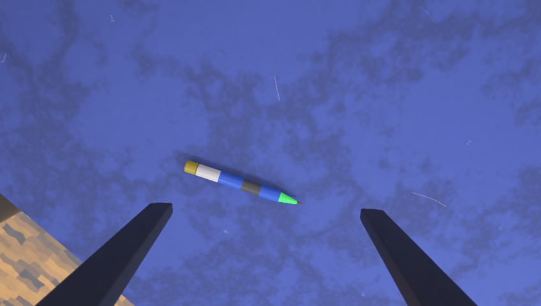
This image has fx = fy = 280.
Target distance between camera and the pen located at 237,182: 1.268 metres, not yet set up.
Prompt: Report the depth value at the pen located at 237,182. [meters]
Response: Roughly 0.225 metres.

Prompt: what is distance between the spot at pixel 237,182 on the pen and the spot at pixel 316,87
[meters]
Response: 0.096 metres or so.

